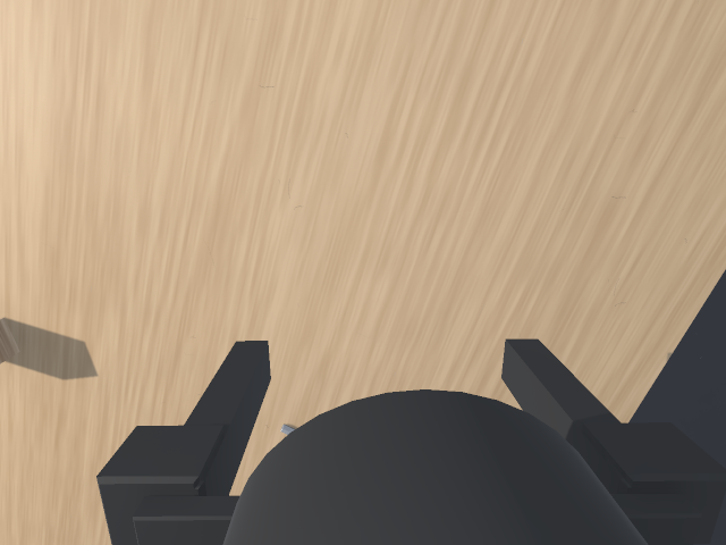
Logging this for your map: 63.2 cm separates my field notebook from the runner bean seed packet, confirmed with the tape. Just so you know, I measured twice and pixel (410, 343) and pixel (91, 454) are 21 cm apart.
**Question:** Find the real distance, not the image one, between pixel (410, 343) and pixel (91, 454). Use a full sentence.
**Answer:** The 3D distance between pixel (410, 343) and pixel (91, 454) comes to 21 cm.

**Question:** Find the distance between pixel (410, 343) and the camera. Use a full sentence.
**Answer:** The camera is separated from pixel (410, 343) by 21.9 cm.

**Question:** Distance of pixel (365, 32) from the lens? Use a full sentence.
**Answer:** In camera coordinates, pixel (365, 32) has a depth of 17.2 cm.

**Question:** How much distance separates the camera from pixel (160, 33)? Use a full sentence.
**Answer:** Pixel (160, 33) is at a depth of 17.3 cm.

